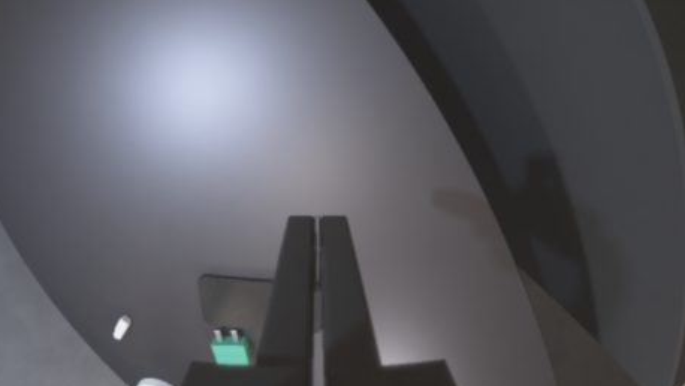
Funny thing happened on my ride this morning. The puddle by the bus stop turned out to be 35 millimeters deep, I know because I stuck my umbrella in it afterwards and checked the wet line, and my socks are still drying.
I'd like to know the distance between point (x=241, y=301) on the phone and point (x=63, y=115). 325 millimeters
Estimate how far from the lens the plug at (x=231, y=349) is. 363 millimeters
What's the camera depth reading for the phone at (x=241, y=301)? 361 millimeters
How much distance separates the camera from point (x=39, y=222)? 331 millimeters
